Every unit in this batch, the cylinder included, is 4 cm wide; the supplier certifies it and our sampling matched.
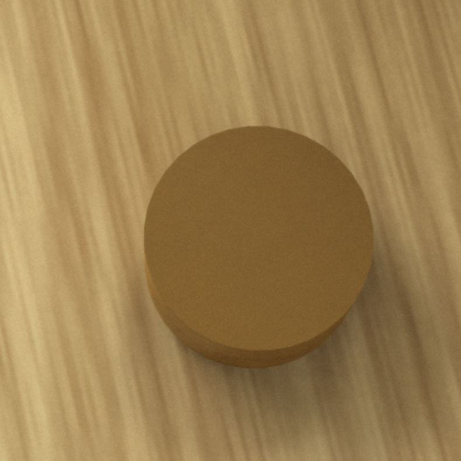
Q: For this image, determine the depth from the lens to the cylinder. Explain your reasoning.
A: True span ≈ 4.0 cm (your figure)
Edge pixels: (144, 246), (373, 246)
Apparent span = 373 − 144 = 229 px
Focal length ≈ 1680 px
Distance = focal length × true span / apparent span = 1680 × 4.0 / 229 = 29.3 cm
